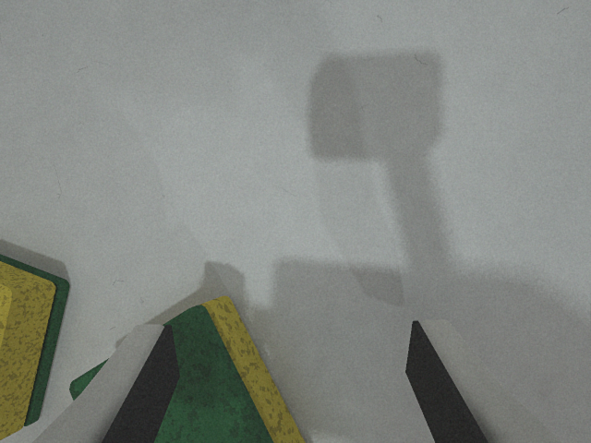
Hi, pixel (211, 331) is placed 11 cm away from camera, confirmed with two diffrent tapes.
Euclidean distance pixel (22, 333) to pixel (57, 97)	11.1 cm
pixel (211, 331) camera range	11 cm
